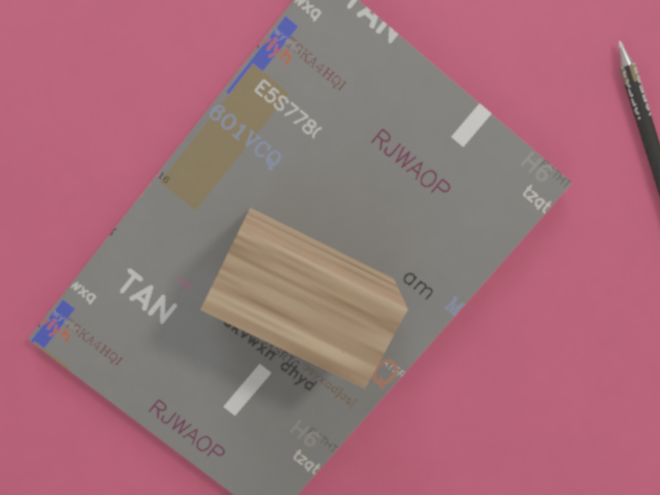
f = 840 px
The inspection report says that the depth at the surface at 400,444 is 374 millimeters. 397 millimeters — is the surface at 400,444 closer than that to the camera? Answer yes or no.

yes

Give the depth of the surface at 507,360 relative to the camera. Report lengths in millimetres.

368

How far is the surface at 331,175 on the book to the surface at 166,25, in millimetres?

91

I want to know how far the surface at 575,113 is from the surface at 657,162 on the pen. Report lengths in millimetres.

38

